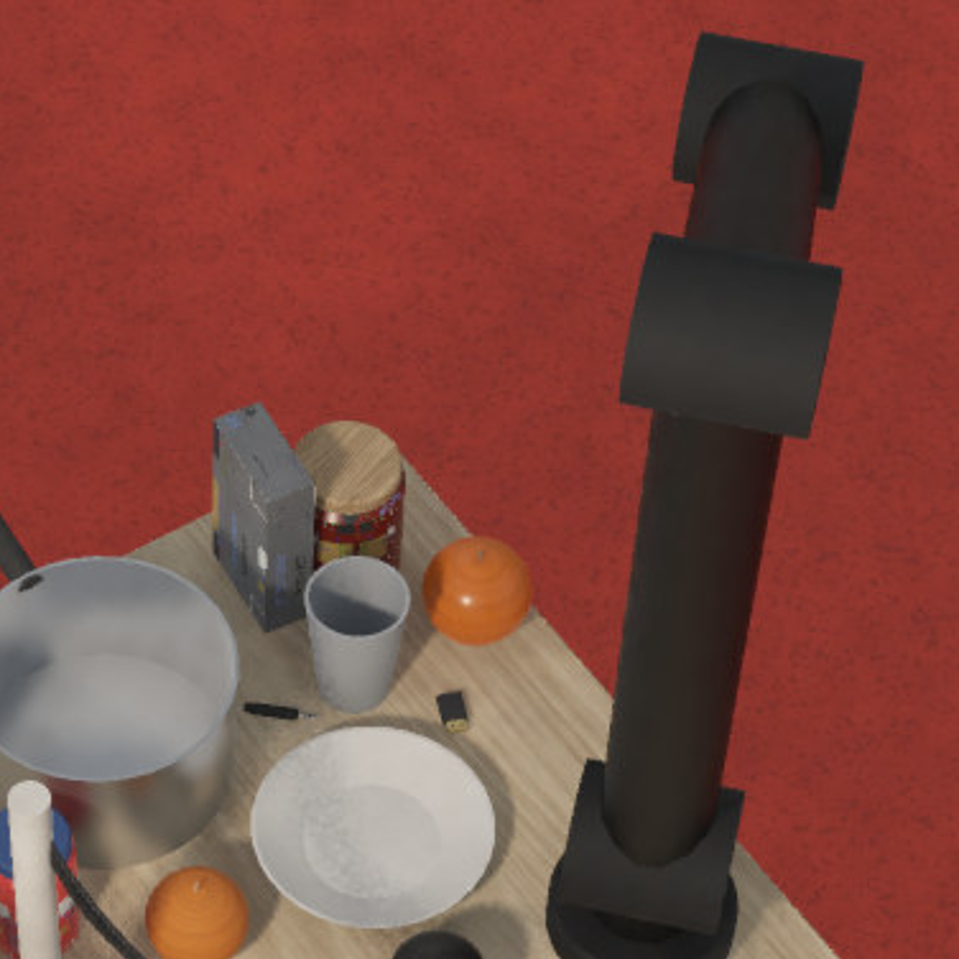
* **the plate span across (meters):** 0.17
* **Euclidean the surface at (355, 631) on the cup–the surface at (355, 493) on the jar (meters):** 0.11
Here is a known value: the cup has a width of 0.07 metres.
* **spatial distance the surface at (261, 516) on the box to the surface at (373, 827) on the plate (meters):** 0.25
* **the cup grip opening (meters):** 0.07
